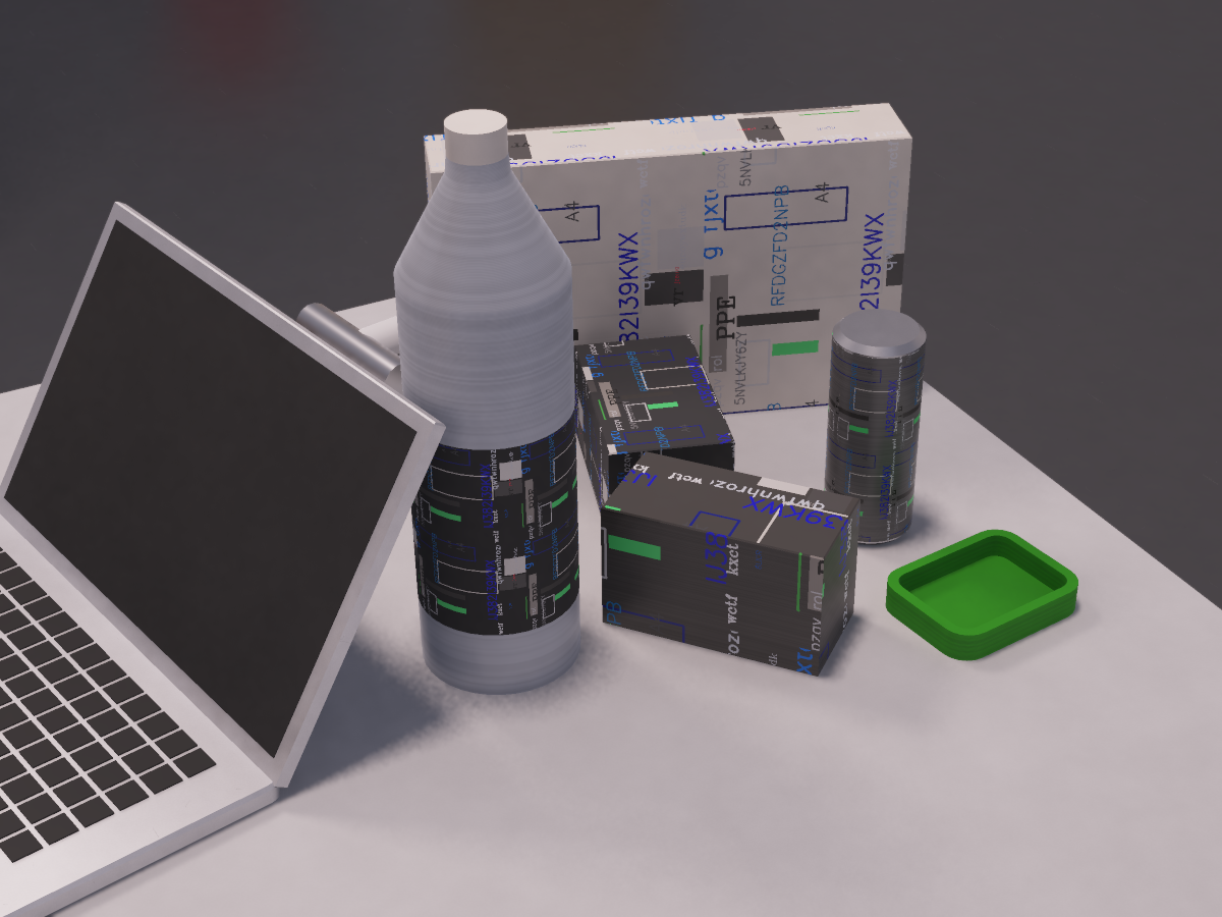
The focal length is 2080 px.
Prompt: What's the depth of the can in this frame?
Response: roughly 1.177 metres

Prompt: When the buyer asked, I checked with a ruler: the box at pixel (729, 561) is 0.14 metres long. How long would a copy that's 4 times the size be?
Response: 0.56 metres

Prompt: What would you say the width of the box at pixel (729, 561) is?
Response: roughly 0.096 metres

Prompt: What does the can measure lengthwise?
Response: roughly 0.137 metres

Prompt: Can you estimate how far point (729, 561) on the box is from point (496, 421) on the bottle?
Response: roughly 0.16 metres

